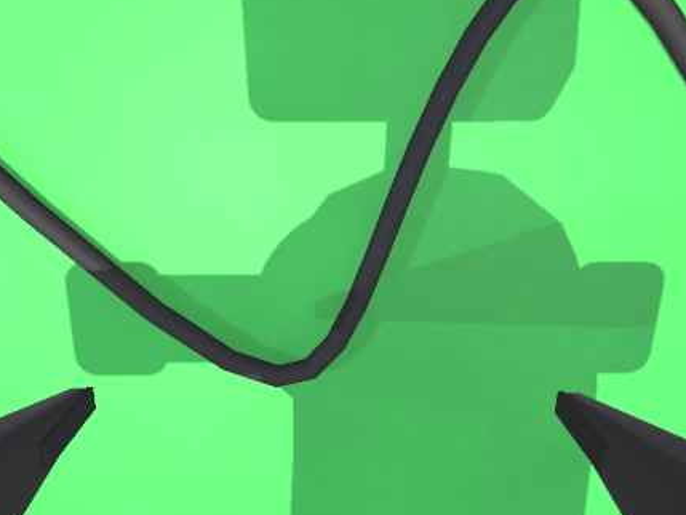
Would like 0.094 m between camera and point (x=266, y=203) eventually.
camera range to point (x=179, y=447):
0.146 m
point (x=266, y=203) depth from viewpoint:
0.127 m
